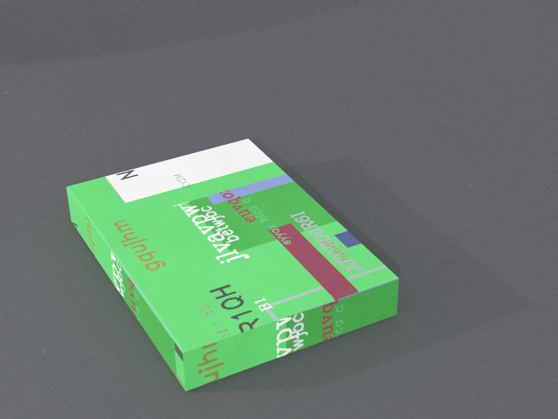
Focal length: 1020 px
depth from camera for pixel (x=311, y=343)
41.6 cm.
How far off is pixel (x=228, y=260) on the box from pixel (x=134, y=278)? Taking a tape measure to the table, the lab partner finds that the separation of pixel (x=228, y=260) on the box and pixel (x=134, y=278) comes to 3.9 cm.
3.9 cm.
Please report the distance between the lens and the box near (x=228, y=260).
42 cm.
